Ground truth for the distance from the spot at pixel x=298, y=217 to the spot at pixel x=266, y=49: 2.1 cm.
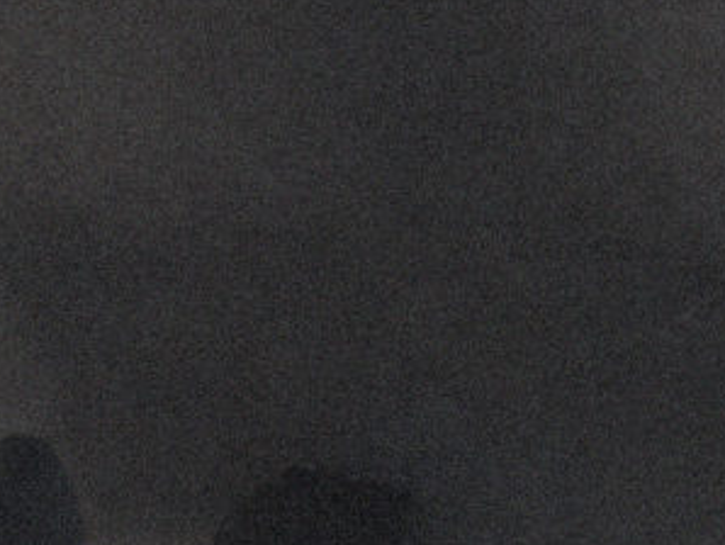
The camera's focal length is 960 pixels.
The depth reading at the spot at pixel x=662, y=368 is 12 cm.
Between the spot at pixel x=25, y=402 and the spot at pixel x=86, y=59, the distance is 5.5 cm.
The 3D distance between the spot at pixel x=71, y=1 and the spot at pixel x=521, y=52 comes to 4.6 cm.
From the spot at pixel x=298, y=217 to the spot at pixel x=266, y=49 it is 2.1 cm.
